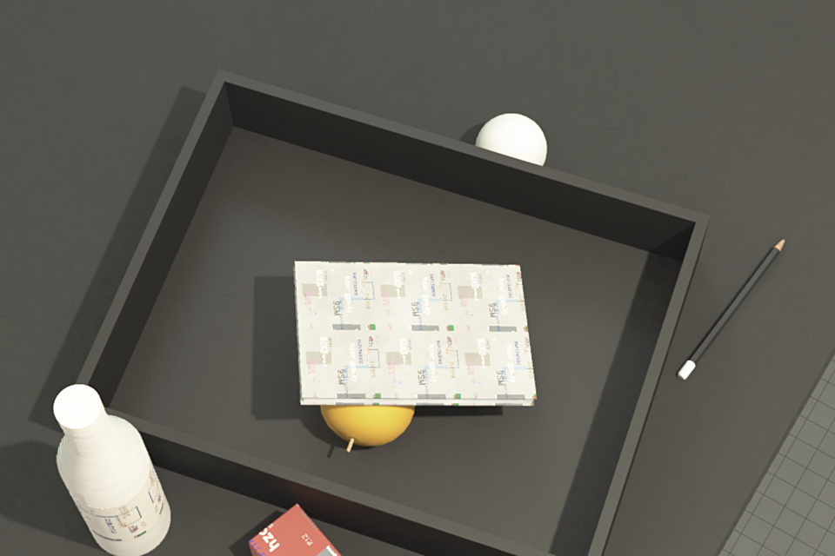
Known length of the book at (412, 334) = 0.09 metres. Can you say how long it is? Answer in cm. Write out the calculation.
Physical size = 9.0 cm (given)
There's nothing to calculate: the length is 9.0 cm.
